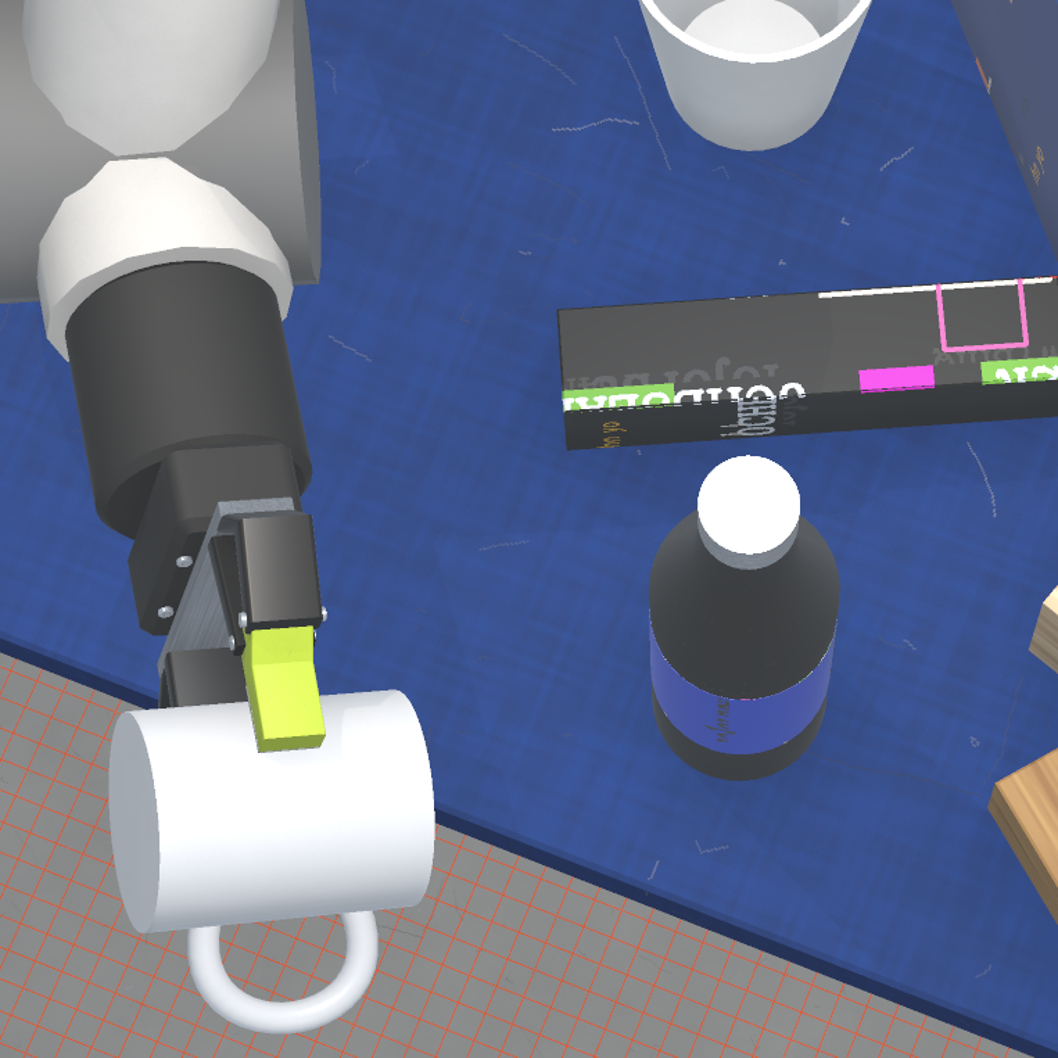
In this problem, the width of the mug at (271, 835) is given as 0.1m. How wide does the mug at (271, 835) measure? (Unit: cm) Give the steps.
True size ≈ 10.0 cm (as stated)
No estimate is needed, so the answer is 10.0 cm.
